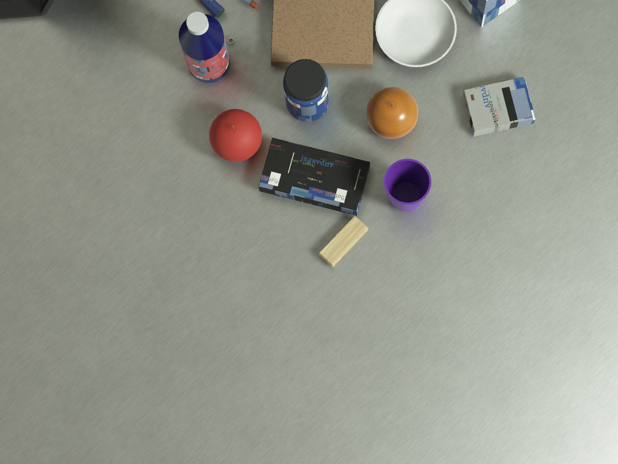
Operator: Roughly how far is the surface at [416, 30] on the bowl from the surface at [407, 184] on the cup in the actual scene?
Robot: ~0.24 m
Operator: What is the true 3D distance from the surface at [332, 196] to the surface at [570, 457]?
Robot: ~0.5 m
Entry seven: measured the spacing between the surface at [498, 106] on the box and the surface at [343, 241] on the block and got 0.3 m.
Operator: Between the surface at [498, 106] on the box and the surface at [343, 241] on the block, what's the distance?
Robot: 0.3 m
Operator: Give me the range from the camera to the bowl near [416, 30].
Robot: ~2.55 m
